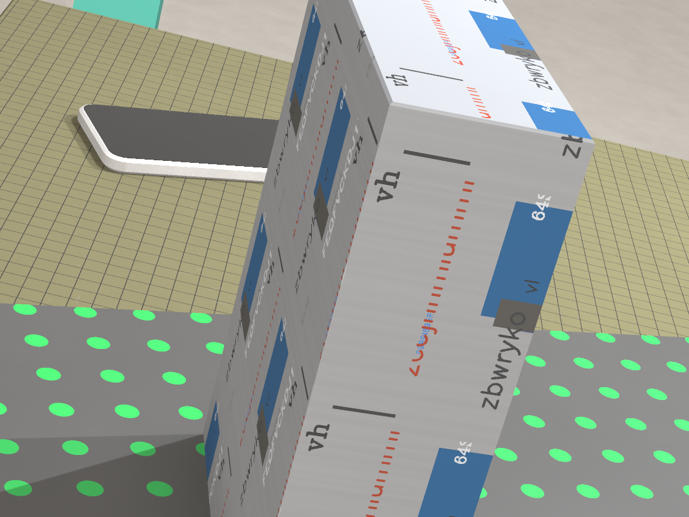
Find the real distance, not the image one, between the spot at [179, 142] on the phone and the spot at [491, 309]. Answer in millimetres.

445 millimetres

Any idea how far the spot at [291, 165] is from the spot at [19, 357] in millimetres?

169 millimetres

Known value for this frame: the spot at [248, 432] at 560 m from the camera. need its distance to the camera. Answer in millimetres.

Roughly 556 millimetres. The 560 m figure must have the wrong number or unit.

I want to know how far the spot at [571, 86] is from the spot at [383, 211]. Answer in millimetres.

2891 millimetres

